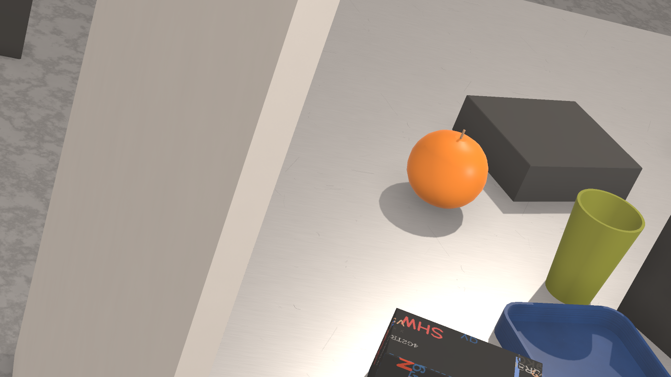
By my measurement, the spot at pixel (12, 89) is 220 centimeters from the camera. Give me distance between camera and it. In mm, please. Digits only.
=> 2200
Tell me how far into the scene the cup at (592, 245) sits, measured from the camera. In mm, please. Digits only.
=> 870
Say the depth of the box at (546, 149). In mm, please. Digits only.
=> 1026
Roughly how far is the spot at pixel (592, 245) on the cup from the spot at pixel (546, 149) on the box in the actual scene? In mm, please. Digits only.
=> 174
